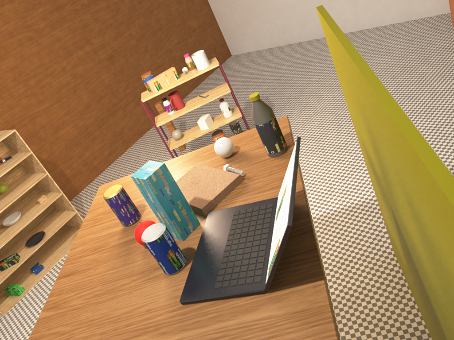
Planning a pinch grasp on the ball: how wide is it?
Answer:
0.064 m.
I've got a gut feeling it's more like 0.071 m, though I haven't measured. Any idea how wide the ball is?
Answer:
0.064 m.
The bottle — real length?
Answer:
0.21 m.
